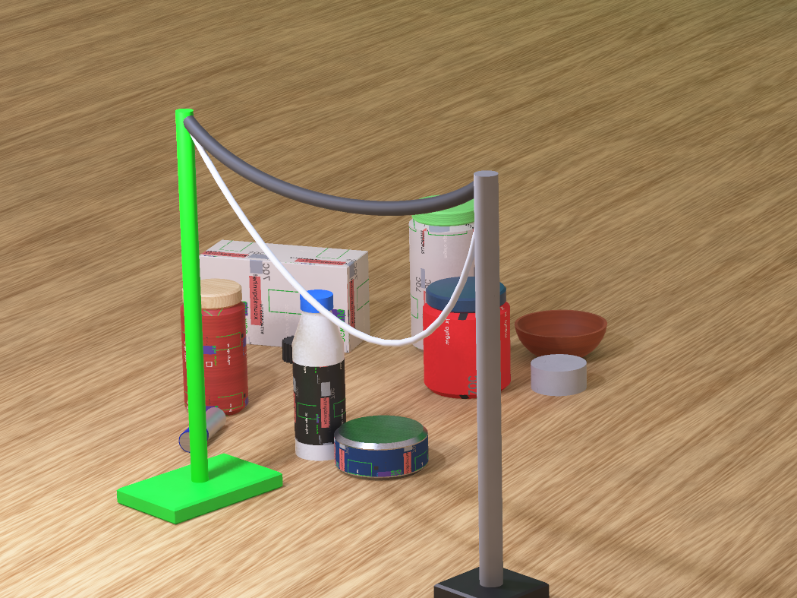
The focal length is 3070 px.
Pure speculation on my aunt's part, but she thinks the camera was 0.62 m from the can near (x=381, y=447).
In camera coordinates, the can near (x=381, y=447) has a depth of 2.74 m.
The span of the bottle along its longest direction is 0.14 m.
